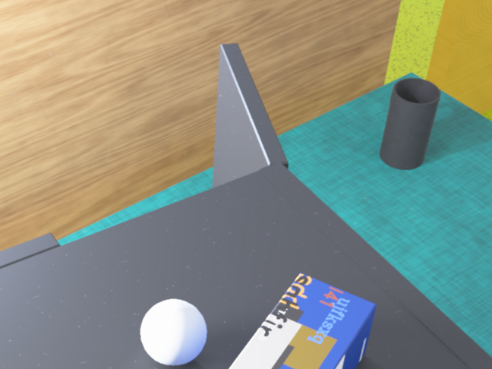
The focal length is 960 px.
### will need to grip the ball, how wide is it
3 centimetres wide.

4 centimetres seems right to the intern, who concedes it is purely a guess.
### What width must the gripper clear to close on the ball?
Approximately 3 centimetres.

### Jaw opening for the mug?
Somewhere near 7 centimetres.

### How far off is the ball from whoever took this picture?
50 centimetres, roughly.

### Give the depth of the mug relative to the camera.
Somewhere near 137 centimetres.

